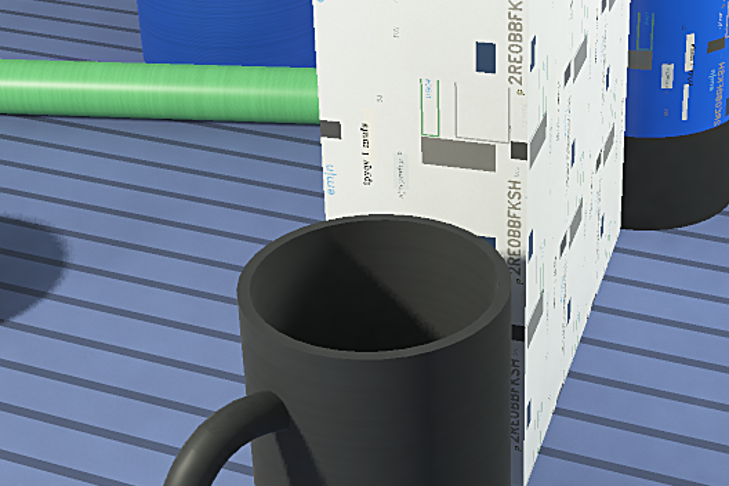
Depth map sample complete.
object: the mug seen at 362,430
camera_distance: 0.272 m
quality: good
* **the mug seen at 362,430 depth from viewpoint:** 0.272 m.
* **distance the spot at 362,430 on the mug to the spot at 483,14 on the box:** 0.087 m.
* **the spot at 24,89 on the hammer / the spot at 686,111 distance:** 0.23 m.
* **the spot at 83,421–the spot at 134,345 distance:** 0.034 m.
